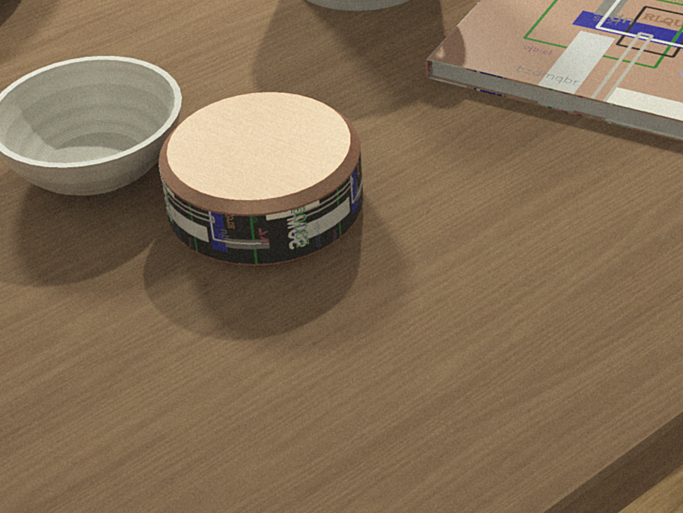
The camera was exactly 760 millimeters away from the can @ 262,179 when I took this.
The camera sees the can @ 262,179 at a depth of 760 millimeters.
